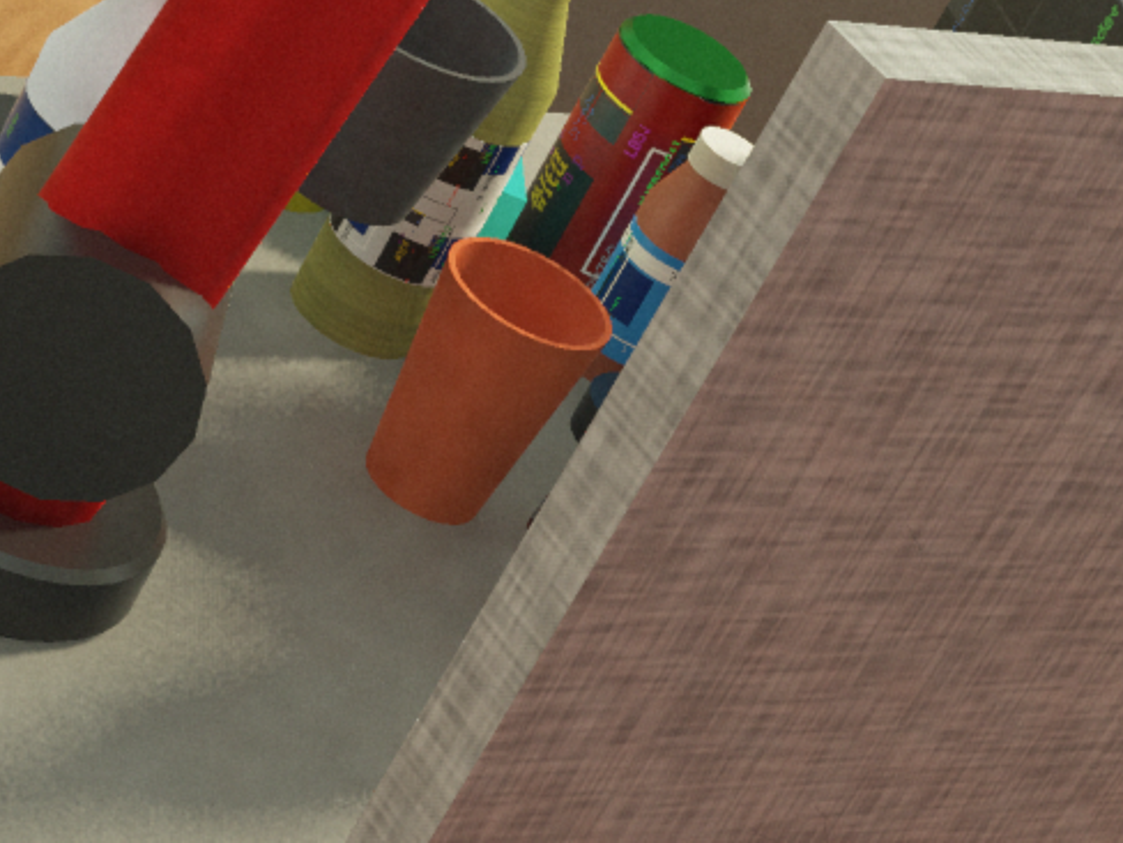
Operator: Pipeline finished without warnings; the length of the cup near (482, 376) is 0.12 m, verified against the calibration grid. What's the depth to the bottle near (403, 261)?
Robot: About 1.92 m.
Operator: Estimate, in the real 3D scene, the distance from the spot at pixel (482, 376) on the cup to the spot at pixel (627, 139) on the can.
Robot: About 0.26 m.
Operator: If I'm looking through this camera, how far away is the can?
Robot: About 2.03 m.
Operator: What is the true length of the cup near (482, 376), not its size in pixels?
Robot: 0.12 m.
